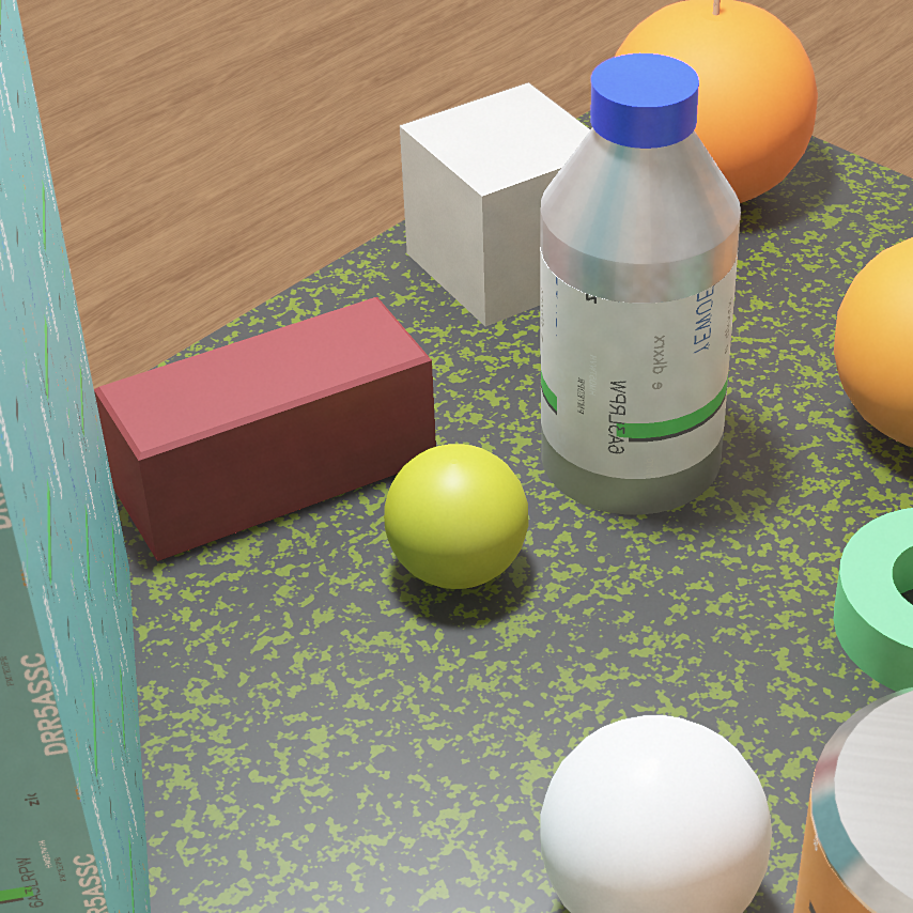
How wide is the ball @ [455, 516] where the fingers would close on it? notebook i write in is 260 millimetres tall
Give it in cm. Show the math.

Distance ~ 55.2 cm
Edge pixels: (405, 567), (507, 465)
Span in pixels = sqrt((507 - 405)**2 + (567 - 465)**2) = 144 px
Focal length ~ 1900 px
Actual span = distance * span in pixels / focal length = 55.2 * 144 / 1900 = 4.2 cm
